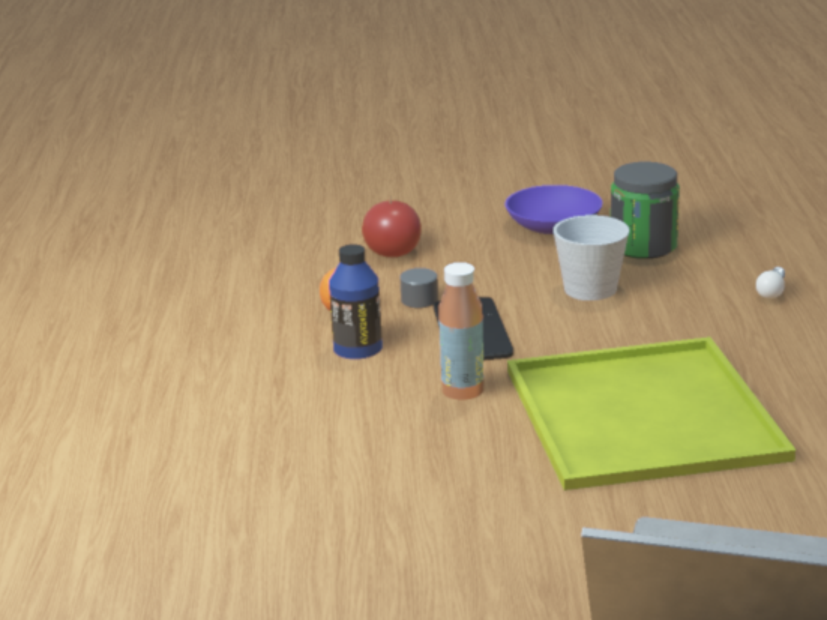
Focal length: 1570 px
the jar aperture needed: 0.08 m.
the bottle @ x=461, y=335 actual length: 0.15 m.
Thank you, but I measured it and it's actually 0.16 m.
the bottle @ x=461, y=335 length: 0.16 m.
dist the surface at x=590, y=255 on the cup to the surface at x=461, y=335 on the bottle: 0.29 m.
